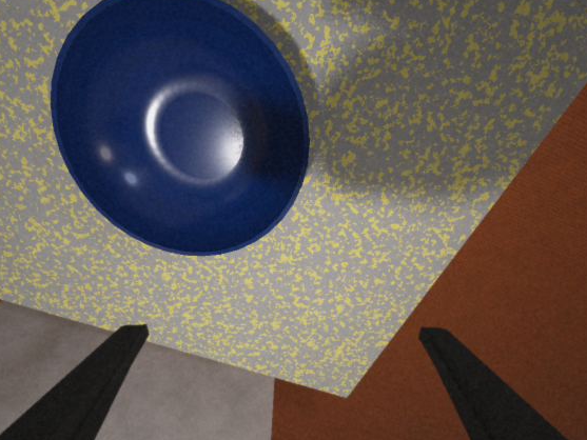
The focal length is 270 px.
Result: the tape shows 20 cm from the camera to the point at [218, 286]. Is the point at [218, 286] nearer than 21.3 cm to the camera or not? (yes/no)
Yes.

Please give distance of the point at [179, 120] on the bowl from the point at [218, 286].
11.8 cm.

